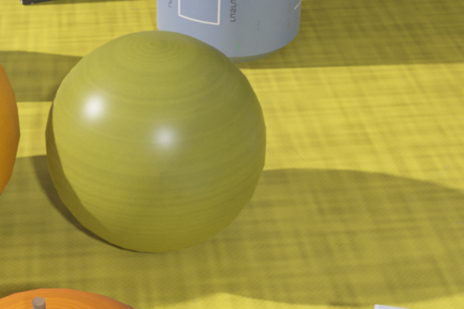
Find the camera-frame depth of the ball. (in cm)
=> around 26.4 cm
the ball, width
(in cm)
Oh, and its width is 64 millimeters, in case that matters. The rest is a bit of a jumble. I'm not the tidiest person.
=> 6.4 cm
